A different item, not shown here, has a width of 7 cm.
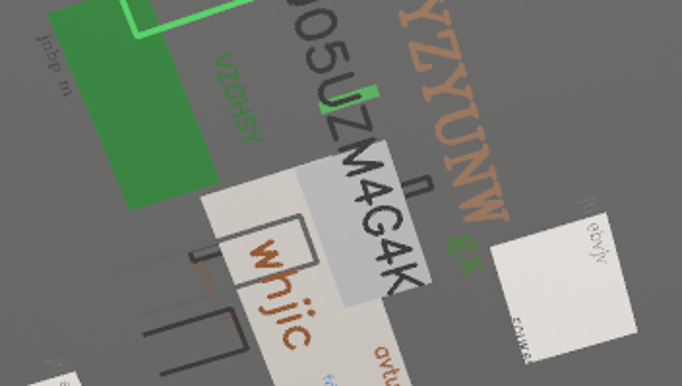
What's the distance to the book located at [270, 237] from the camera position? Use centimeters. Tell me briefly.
It's 13.3 cm away.

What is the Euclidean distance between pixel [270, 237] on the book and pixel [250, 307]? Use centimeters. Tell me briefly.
It comes to 0.8 cm.

